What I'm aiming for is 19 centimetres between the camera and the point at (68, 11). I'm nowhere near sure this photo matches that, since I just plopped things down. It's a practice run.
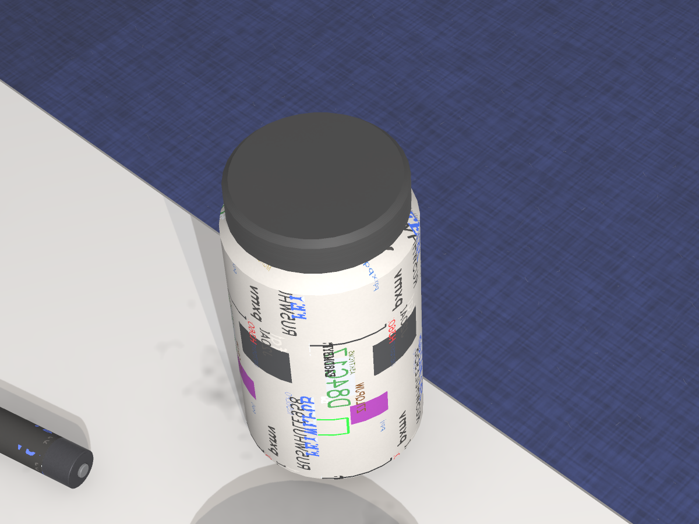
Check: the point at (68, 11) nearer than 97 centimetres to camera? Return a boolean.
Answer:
false
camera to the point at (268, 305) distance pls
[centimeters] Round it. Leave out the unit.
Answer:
54
